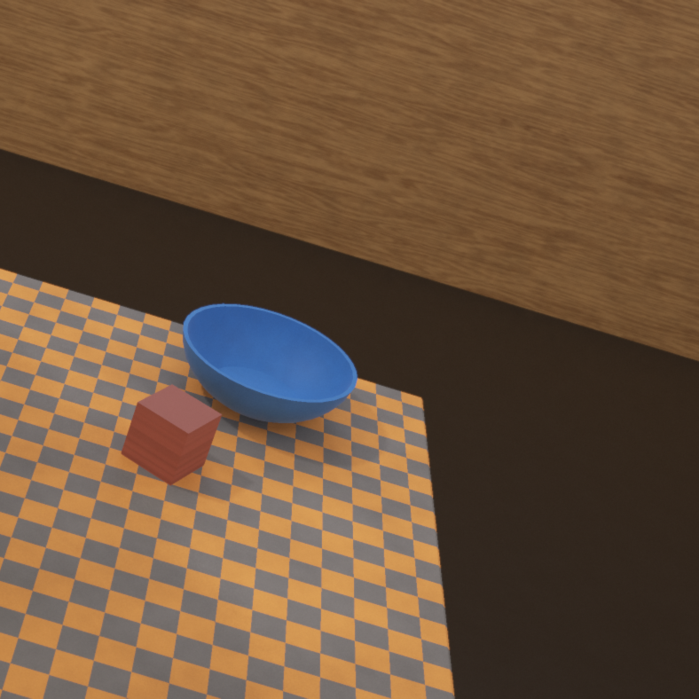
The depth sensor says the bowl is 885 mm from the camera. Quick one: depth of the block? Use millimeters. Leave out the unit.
745
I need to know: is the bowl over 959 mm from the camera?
no
